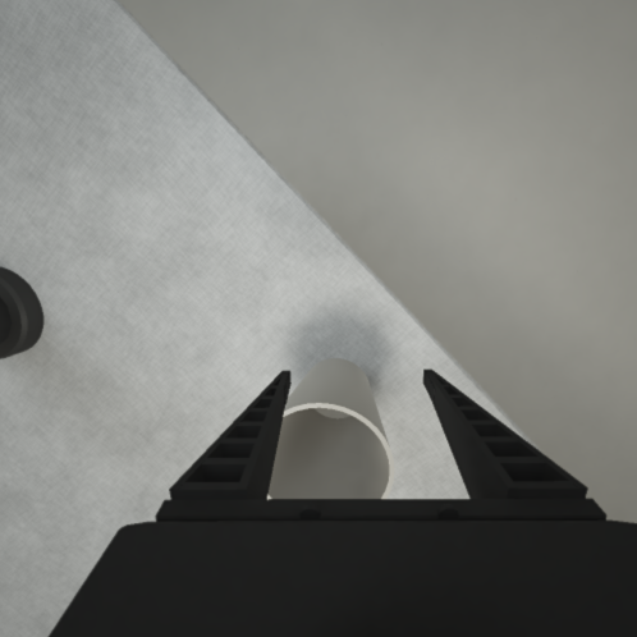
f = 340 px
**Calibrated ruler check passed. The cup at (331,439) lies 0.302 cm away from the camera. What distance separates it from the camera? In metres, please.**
0.302 cm can't be right. It looks like about 0.302 meters.

